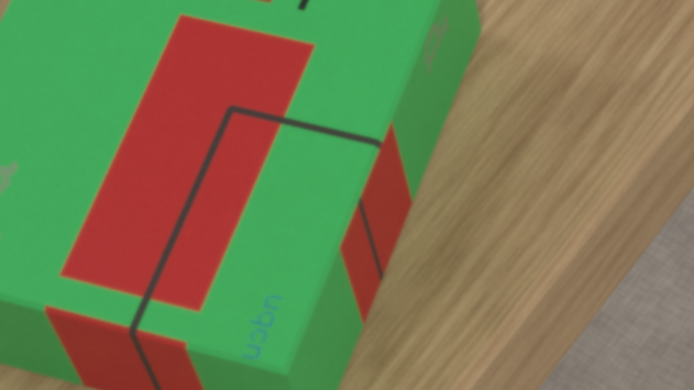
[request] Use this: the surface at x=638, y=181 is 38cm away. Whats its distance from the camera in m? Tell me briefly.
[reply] That's given as 0.38 m.
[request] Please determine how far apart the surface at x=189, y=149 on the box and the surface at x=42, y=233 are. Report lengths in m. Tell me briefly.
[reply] 0.023 m
